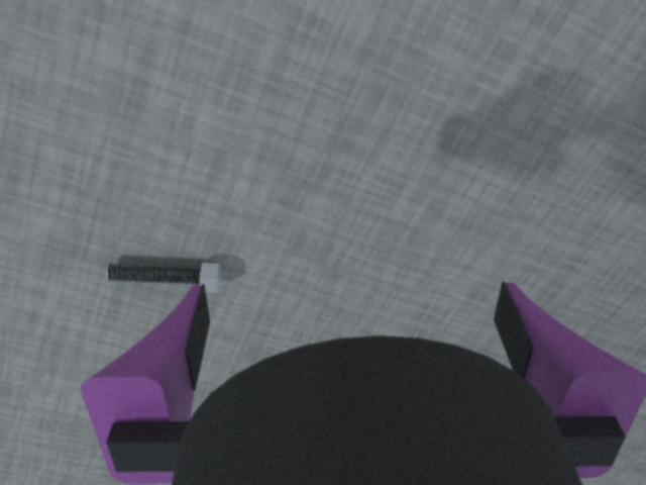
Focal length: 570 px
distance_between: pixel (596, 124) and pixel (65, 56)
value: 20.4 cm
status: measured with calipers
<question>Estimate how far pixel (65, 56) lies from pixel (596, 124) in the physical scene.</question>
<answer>20.4 cm</answer>
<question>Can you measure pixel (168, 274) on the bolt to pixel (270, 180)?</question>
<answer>Approx. 6.1 cm</answer>
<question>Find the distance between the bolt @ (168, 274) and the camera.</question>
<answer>Approx. 24.6 cm</answer>
